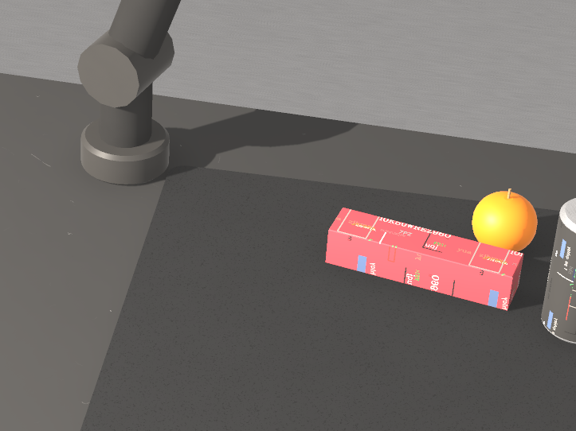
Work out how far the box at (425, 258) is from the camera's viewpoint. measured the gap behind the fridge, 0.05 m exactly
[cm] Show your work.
True span ≈ 5.4 cm
Edges: (416, 286), (430, 230)
Apparent span = √((430 - 416)² + (286 - 230)²) = 58 px
Focal length ≈ 1790 px
Depth = focal length · true span / apparent span = 1790 · 5.4 / 58 = 166.7 cm
